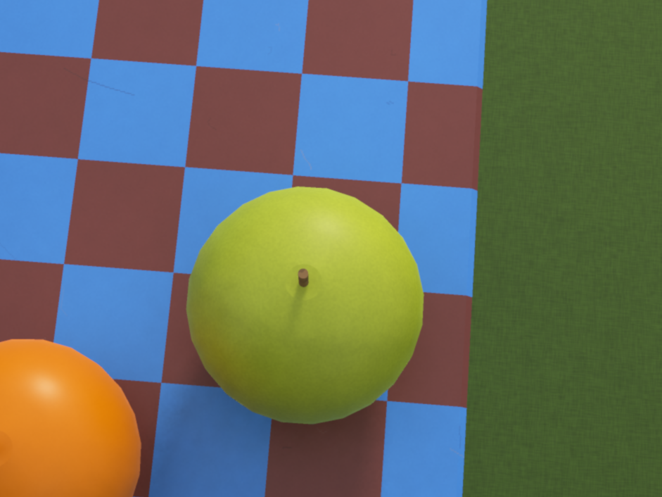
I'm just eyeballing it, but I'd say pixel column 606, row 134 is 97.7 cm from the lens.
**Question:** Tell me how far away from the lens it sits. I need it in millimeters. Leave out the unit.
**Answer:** 1291

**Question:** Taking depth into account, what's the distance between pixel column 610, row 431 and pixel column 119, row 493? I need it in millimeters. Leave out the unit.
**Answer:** 979

